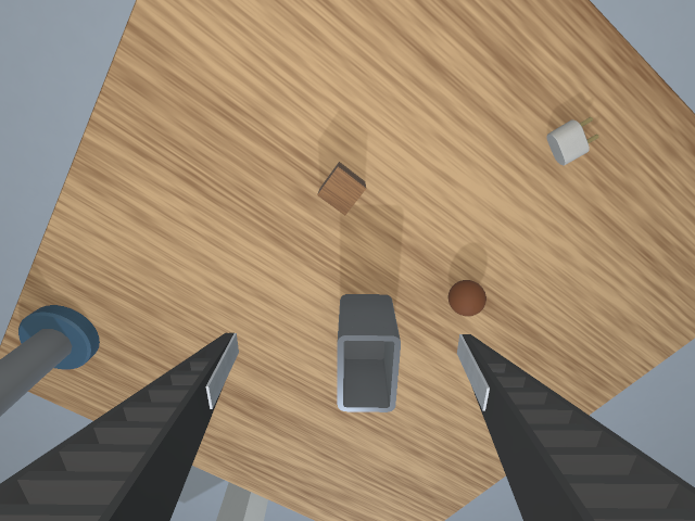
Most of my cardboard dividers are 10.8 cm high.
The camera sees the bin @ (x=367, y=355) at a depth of 47.6 cm.
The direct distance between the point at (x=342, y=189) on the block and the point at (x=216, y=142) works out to 14.3 cm.
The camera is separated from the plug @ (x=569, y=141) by 34.6 cm.
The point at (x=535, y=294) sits 43.9 cm from the camera.
